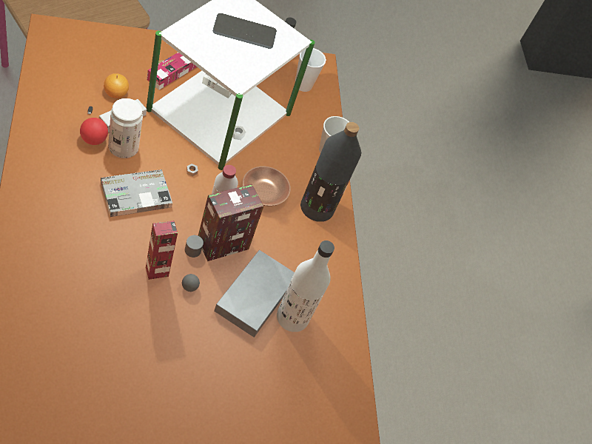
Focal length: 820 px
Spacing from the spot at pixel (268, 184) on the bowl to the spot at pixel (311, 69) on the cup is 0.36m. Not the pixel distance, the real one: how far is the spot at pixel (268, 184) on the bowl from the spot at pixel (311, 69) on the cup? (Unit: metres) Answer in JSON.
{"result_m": 0.36}
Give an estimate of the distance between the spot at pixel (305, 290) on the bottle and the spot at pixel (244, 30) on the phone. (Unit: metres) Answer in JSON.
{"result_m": 0.67}
